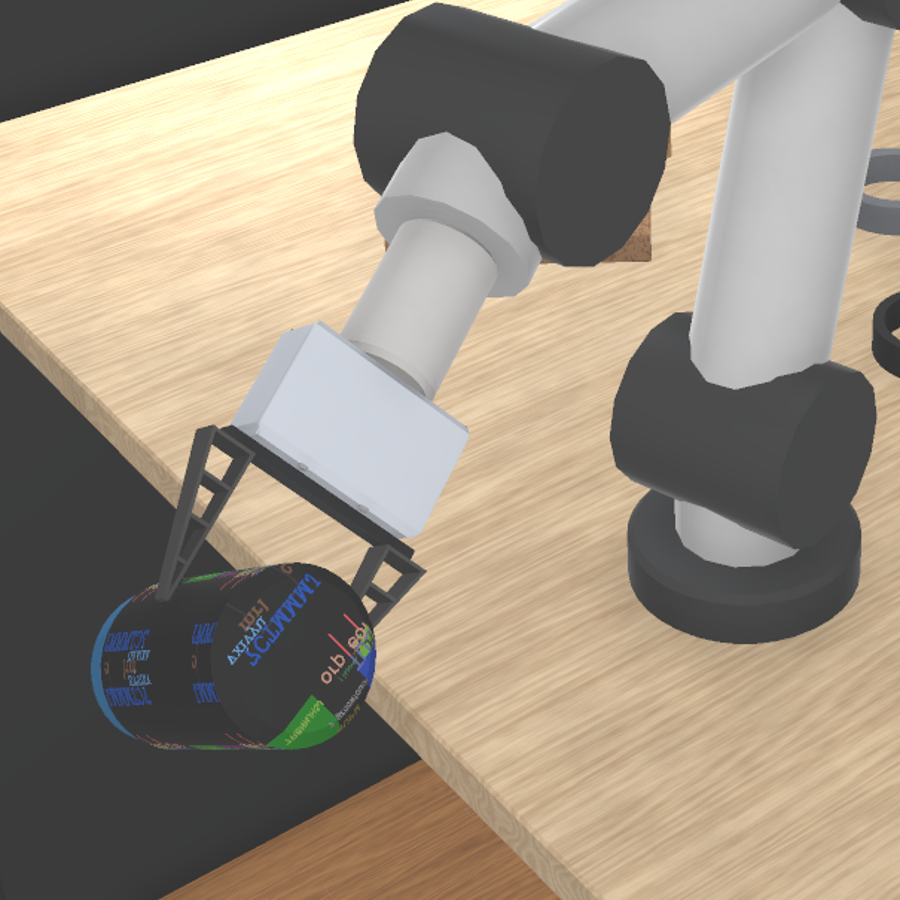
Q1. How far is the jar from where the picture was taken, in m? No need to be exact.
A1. 0.82

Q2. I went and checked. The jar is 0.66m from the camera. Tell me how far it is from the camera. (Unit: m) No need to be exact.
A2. 0.66

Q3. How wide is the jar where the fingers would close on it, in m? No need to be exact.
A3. 0.05

